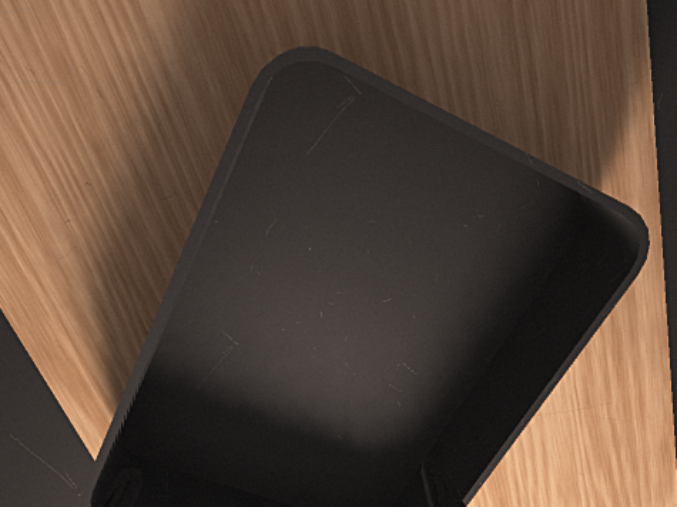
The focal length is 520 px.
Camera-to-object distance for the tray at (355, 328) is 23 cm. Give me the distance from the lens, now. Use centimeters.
23 cm
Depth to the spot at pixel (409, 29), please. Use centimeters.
About 18.7 cm
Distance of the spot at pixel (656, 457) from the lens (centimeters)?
About 27.4 cm
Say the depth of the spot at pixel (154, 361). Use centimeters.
About 23 cm
